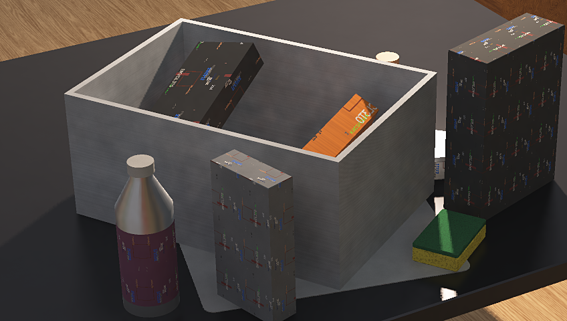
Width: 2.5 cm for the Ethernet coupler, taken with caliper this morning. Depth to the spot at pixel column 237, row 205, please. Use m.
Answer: 1.65
